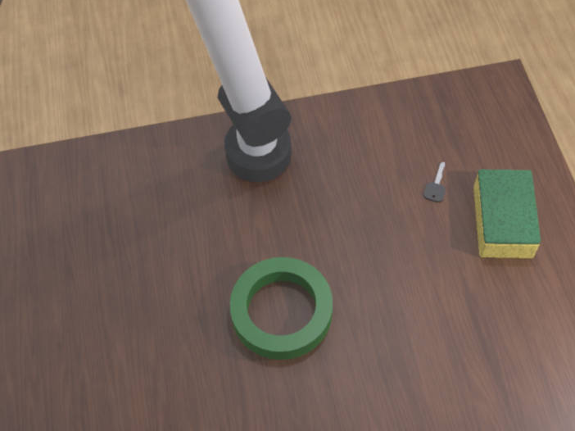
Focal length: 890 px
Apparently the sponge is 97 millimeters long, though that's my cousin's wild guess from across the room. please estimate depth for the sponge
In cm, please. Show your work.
Actual size ≈ 10.4 cm
Edge pixels: (503, 169), (510, 257)
Size in pixels = √((510 - 503)² + (257 - 169)²) = 88 px
Distance from the camera = focal length × actual size / size in pixels = 890 × 10.4 / 88 = 105.2 cm
